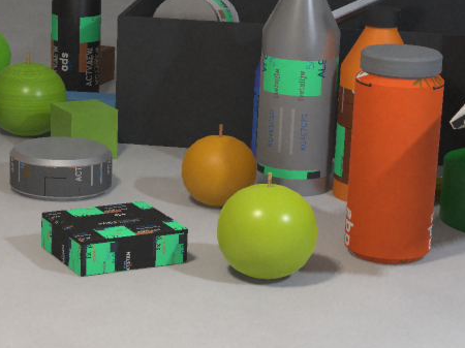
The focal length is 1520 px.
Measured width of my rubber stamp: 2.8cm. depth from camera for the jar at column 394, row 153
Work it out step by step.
Real size ≈ 6.2 cm
Opposite edges: (350, 150), (437, 157)
Size in pixels = √((437 - 350)² + (157 - 150)²) = 87 px
Depth = focal length × real size / size in pixels = 1520 × 6.2 / 87 = 108.3 cm
